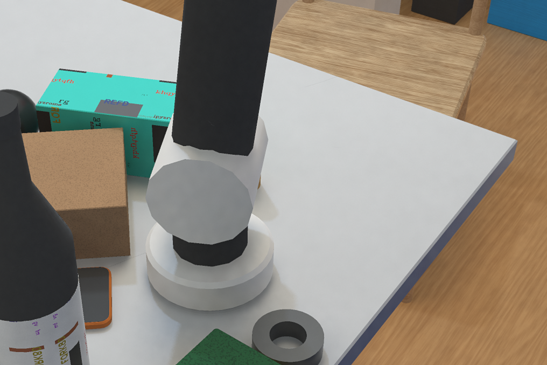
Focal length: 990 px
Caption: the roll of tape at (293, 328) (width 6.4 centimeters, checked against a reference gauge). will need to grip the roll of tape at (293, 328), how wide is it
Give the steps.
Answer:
Physical span = 6.4 cm (as stated)
So the width is 6.4 cm.
